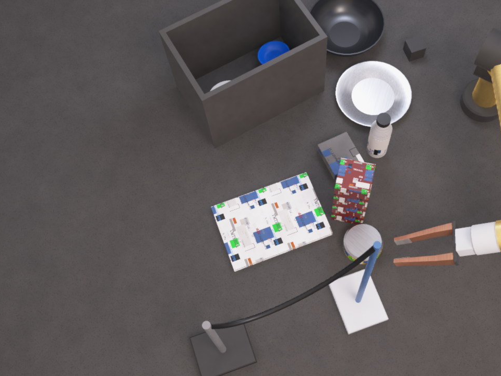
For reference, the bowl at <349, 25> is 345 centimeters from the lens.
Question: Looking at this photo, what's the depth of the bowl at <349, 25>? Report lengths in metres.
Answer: 3.45 m.

